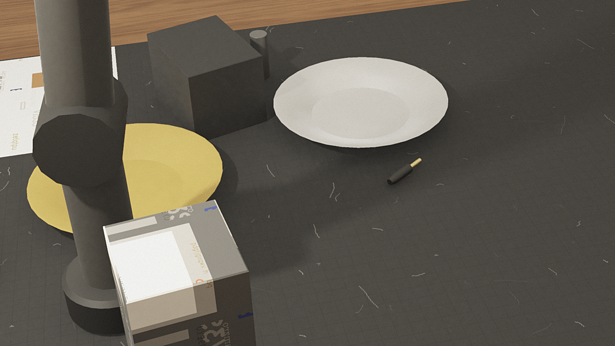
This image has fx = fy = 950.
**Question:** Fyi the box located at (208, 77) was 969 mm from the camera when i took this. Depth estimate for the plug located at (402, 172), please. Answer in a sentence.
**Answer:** The camera is 933 mm from the plug located at (402, 172).

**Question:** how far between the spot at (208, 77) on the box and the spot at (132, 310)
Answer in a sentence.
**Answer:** It comes to 463 mm.

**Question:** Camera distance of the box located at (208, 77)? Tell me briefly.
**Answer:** Depth: 969 mm.

